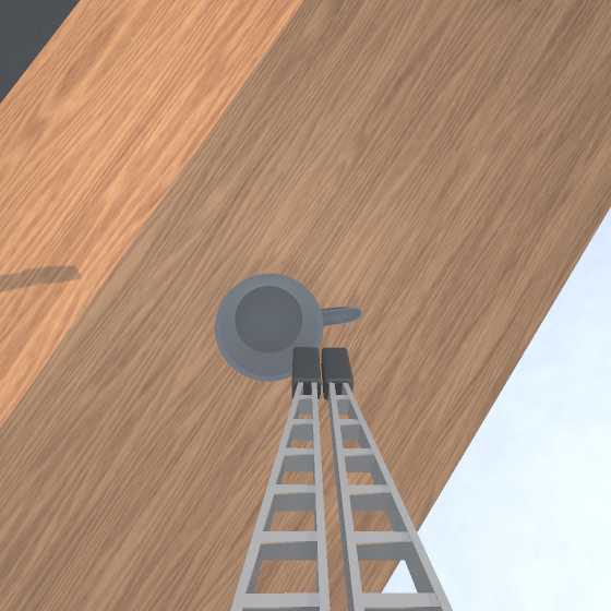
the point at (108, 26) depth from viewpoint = 249 mm
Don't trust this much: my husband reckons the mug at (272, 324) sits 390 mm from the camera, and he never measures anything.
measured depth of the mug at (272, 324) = 266 mm
